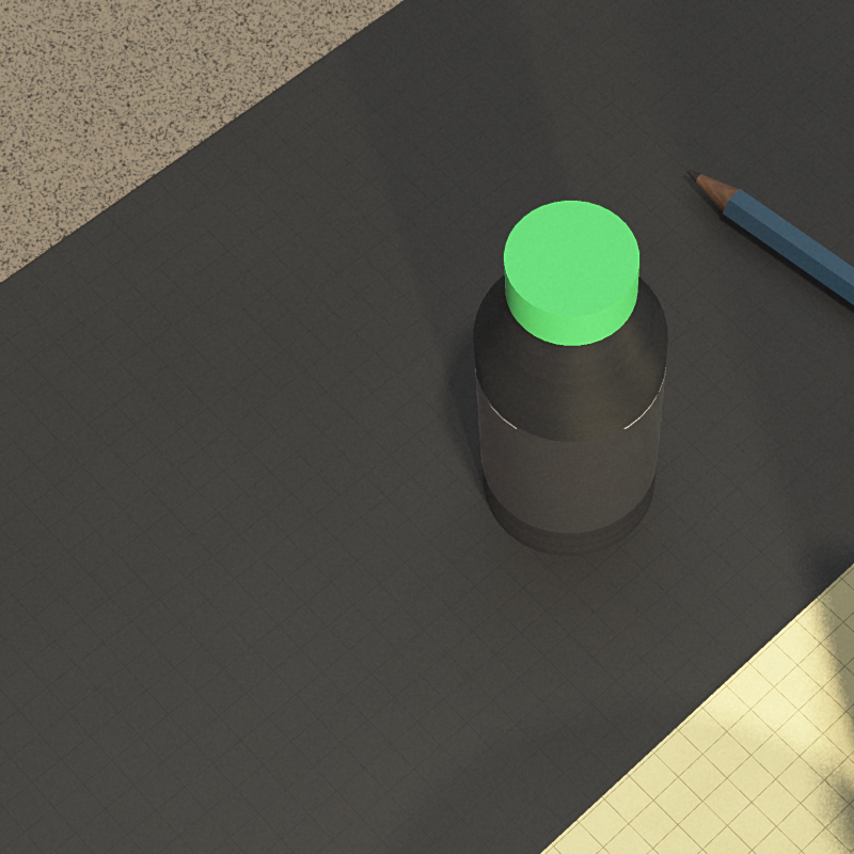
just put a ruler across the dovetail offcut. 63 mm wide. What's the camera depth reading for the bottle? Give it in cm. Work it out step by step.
True size ≈ 4.4 cm
Edge pixels: (476, 378), (664, 378)
Size in the image = 664 - 476 = 188 px
Focal length ≈ 2150 px
Depth = focal length × true size / size in the image = 2150 × 4.4 / 188 = 50.3 cm
